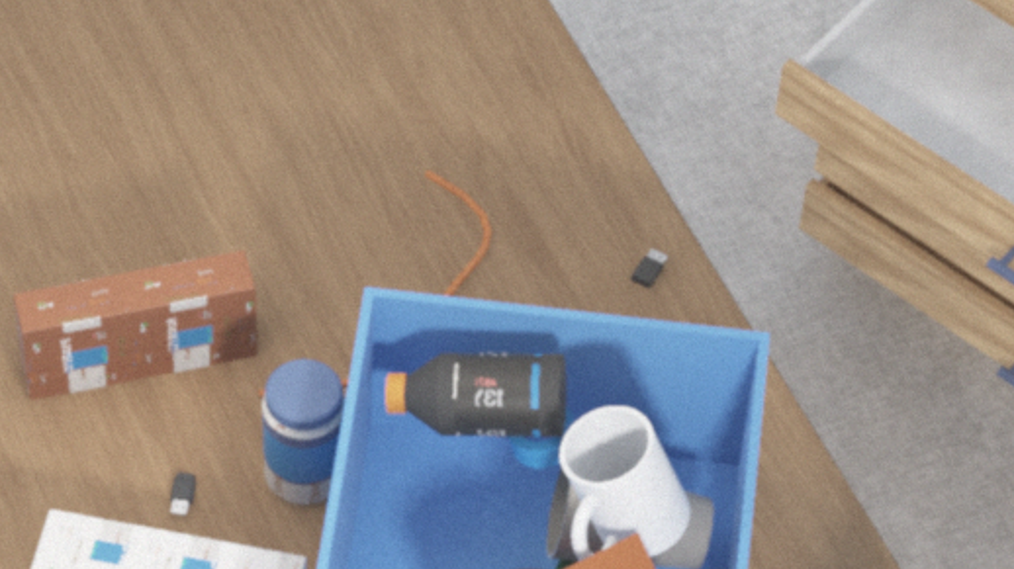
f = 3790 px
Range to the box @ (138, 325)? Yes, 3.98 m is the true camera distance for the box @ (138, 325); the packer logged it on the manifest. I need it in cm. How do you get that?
Distance from the camera ≈ 398.0 cm (from the question)
Answer: 398.0 cm
